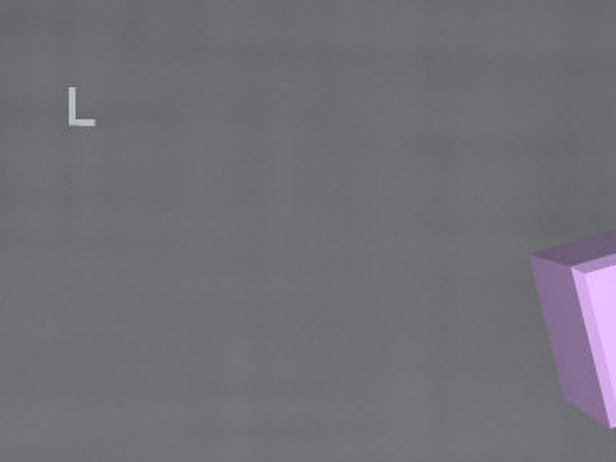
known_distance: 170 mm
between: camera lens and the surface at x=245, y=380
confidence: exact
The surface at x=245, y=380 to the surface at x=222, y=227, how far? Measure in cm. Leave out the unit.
2
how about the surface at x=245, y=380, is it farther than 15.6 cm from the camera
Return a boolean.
true
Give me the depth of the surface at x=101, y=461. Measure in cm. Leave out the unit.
16.9
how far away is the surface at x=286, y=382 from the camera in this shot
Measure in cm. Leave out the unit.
17.1
